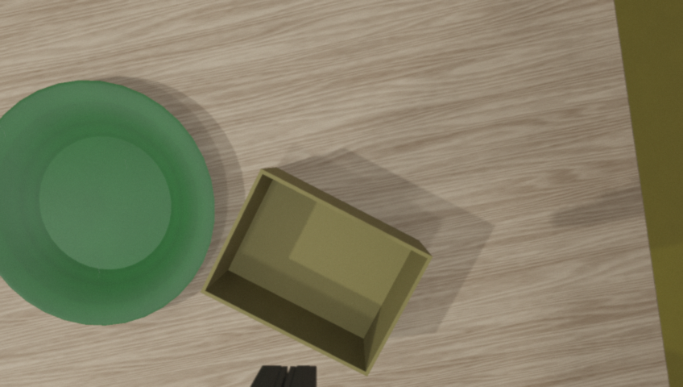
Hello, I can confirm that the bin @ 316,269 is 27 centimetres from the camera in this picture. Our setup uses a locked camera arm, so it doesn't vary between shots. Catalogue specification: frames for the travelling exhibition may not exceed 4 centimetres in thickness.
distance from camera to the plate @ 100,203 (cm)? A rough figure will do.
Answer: 27 centimetres from the camera.
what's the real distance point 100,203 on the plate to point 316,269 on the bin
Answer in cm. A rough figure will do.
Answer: I get 16 centimetres.
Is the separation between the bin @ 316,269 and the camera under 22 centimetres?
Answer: Nope.
